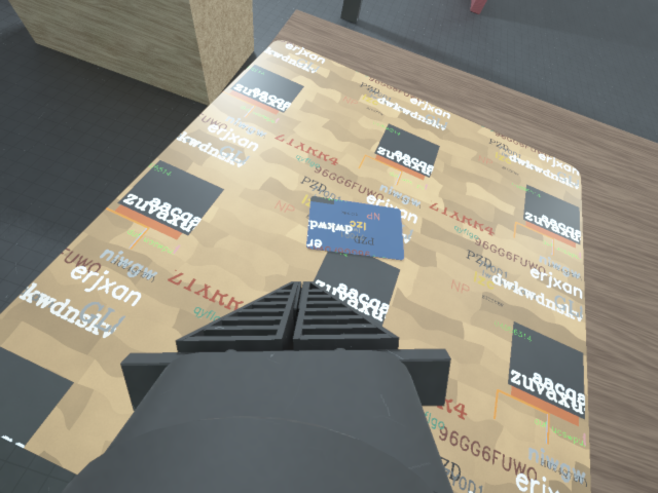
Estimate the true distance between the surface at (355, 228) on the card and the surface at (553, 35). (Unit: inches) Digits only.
101.5

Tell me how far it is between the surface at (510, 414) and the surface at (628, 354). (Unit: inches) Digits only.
5.3

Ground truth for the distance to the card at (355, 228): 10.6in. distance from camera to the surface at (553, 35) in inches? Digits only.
76.9

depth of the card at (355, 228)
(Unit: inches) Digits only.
10.6

